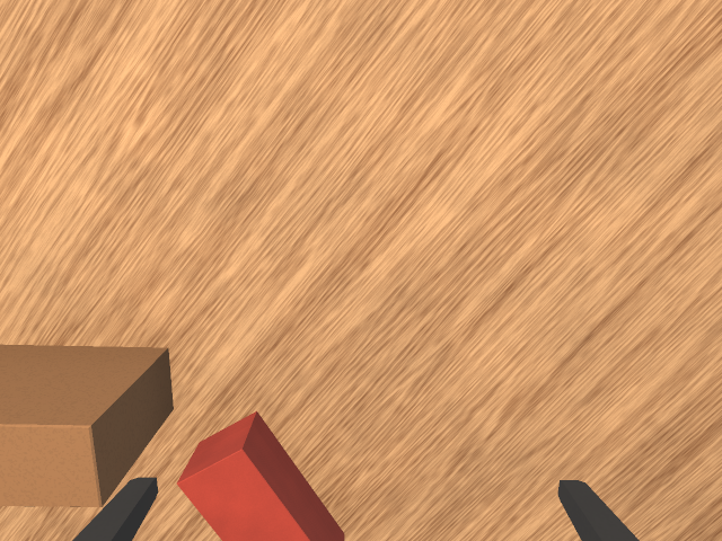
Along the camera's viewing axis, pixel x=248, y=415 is 29.1 centimetres out.
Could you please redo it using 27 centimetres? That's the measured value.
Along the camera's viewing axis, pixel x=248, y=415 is 27 centimetres out.
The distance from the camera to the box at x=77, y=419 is 18.6 centimetres.
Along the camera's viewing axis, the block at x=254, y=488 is 23.9 centimetres out.
